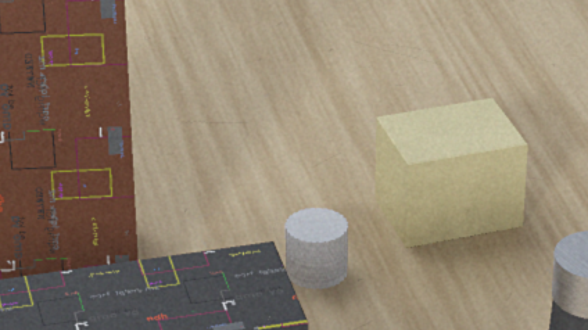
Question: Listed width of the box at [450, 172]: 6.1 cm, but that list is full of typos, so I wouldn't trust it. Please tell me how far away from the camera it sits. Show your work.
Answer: True size ≈ 8.2 cm
Edge pixels: (377, 184), (526, 160)
Apparent size = √((526 - 377)² + (184 - 160)²) = 151 px
Focal length ≈ 2360 px
Depth = focal length · true size / apparent size = 2360 · 8.2 / 151 = 128.2 cm
